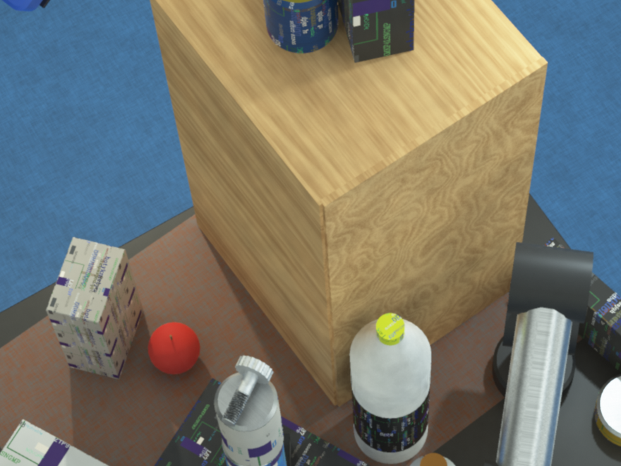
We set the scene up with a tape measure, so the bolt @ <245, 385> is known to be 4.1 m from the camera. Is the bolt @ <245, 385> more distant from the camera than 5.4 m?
No.

